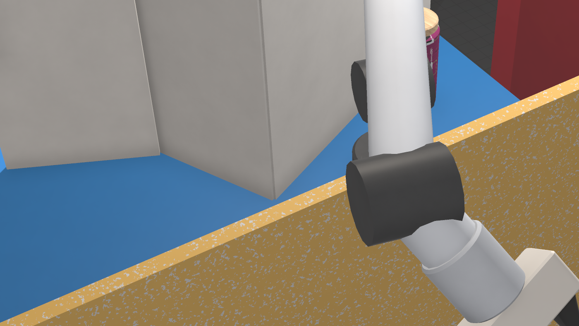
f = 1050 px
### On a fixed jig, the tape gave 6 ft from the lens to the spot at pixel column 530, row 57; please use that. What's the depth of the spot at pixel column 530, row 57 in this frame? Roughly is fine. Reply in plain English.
No need to estimate: it's 6 ft.

